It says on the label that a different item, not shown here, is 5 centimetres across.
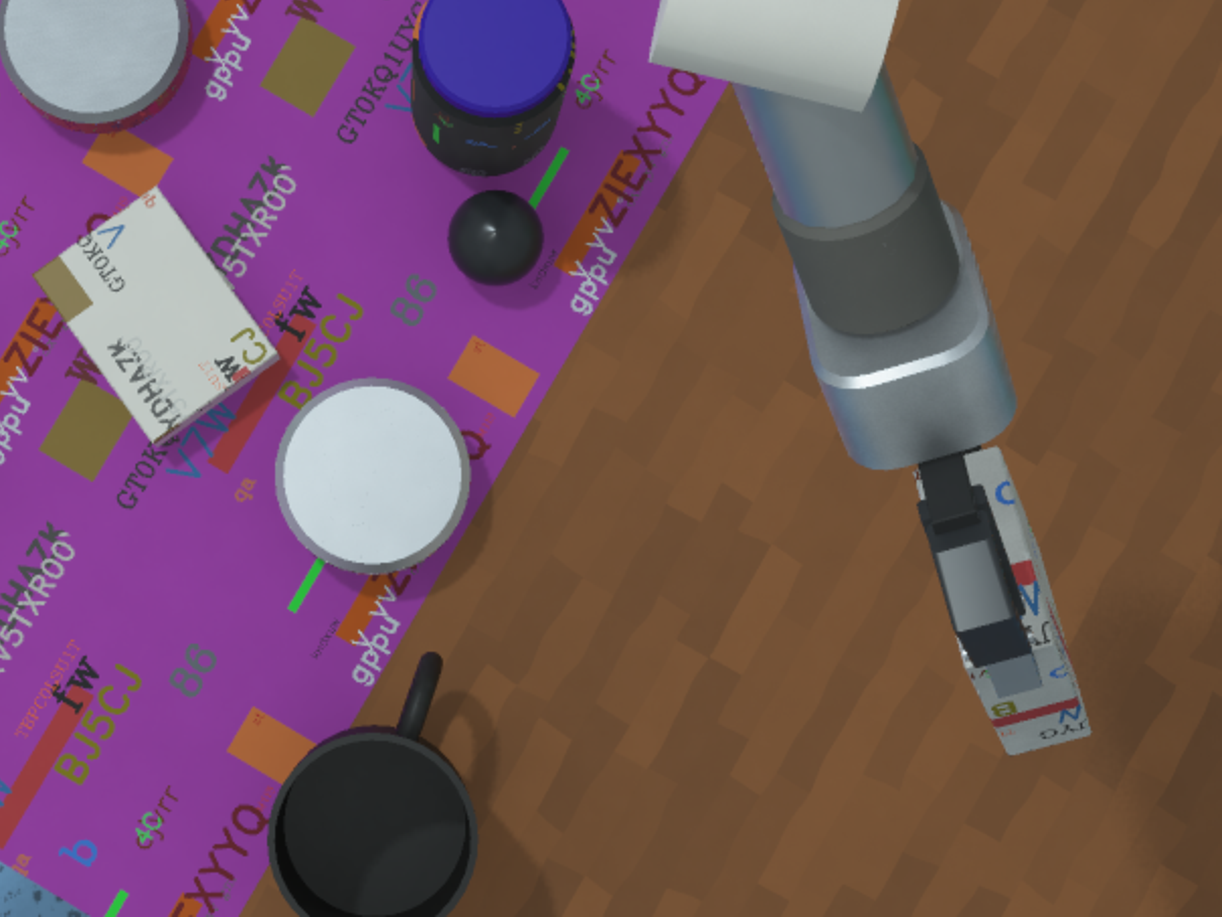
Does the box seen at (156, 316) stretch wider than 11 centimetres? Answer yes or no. no
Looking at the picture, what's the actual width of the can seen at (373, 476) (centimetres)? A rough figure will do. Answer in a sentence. In reality, the can seen at (373, 476) is 8 centimetres wide.
